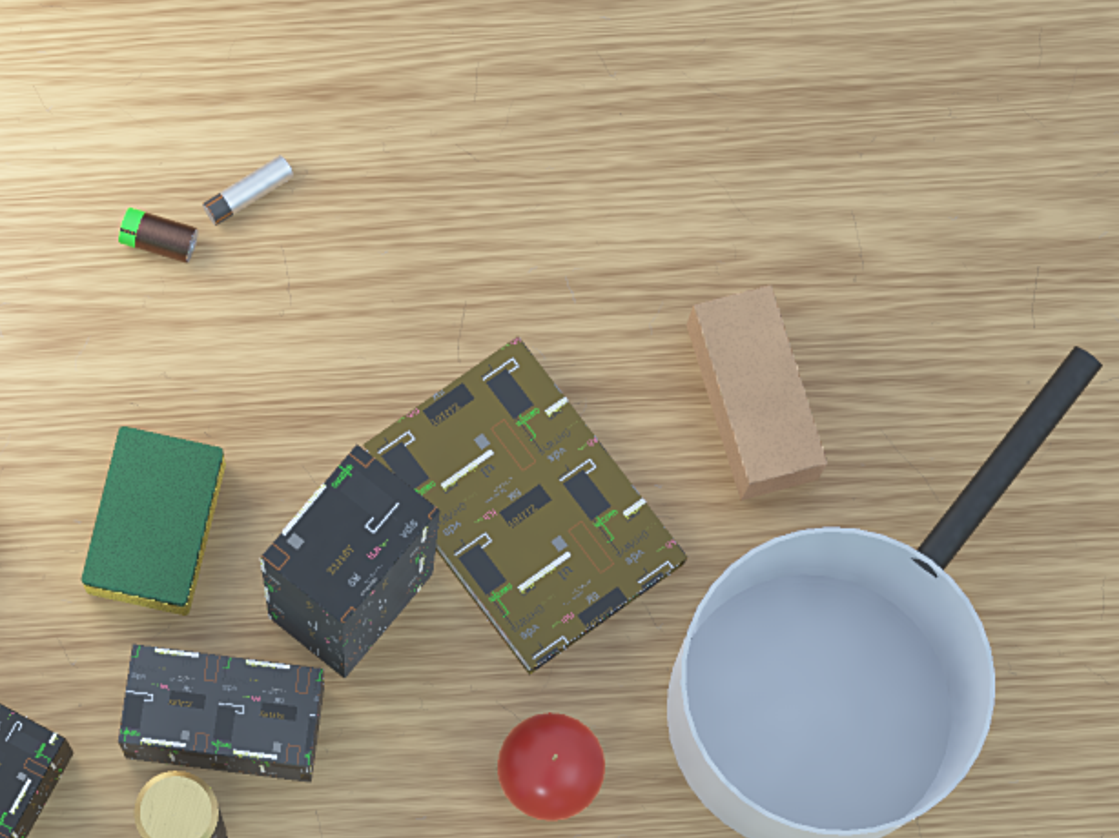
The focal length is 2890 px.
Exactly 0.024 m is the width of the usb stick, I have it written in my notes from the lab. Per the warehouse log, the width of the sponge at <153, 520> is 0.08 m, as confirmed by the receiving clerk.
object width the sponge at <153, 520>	0.08 m
